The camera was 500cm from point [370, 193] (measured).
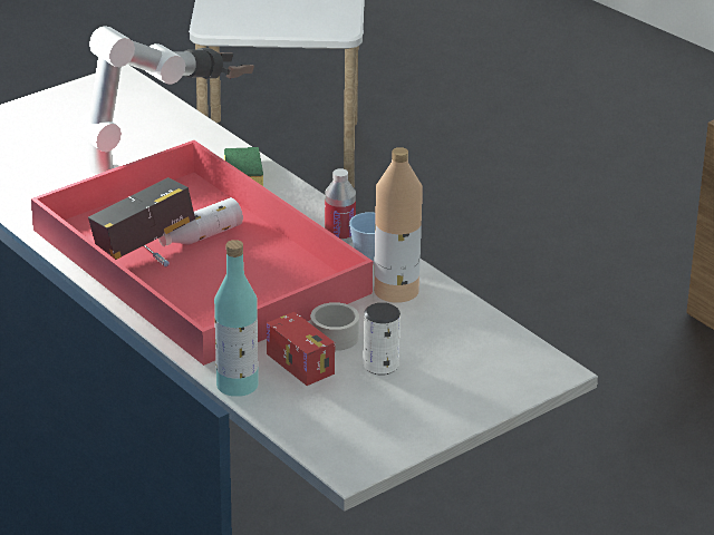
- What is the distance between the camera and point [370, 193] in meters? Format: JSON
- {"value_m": 5}
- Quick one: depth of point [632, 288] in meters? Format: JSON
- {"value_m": 4.68}
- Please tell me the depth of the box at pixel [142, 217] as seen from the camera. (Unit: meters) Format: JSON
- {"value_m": 3.7}
